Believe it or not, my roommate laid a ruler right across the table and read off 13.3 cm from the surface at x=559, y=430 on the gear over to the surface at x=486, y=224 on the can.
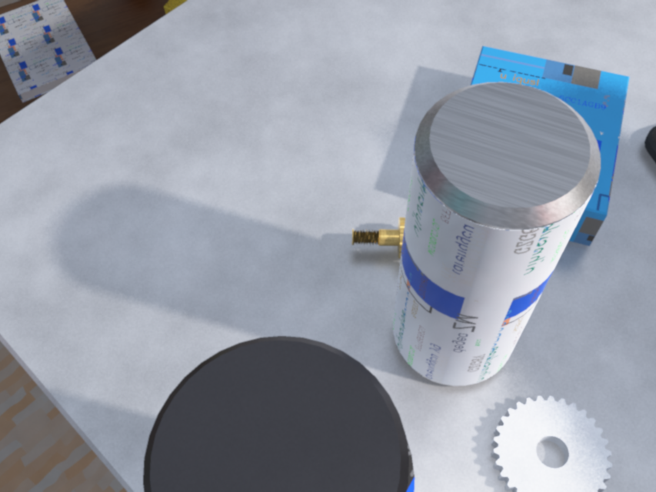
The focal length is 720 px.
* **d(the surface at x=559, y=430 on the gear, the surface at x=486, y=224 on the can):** 13.3 cm.
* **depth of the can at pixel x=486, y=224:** 19.4 cm.
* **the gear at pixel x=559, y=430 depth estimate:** 28.8 cm.
